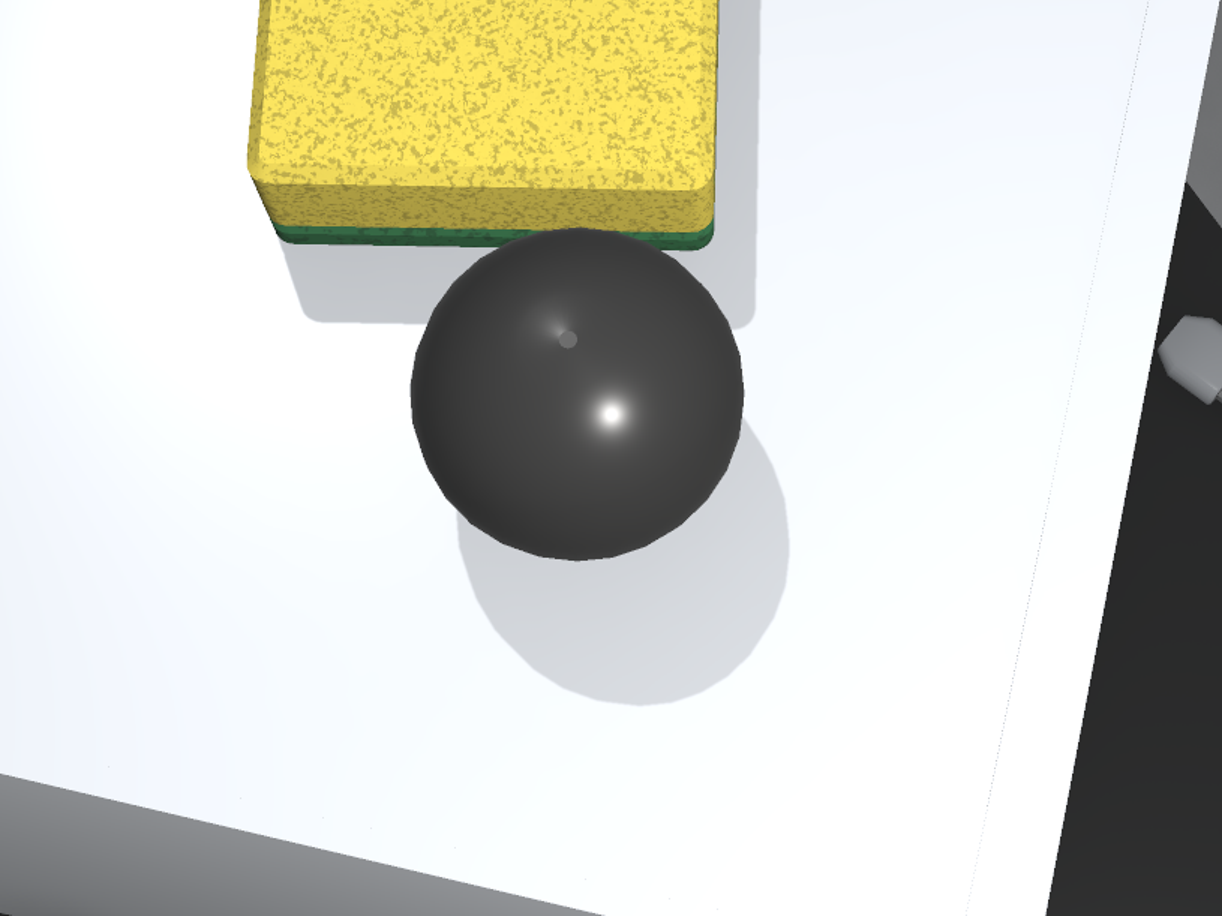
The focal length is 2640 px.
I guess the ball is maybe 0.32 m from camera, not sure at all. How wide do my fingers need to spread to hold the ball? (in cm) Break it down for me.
Depth ≈ 33.1 cm
Edge pixels: (411, 394), (742, 394)
Size in pixels = 742 − 411 = 331 px
Real size = depth × size in pixels ÷ focal length = 33.1 × 331 ÷ 2640 = 4.2 cm
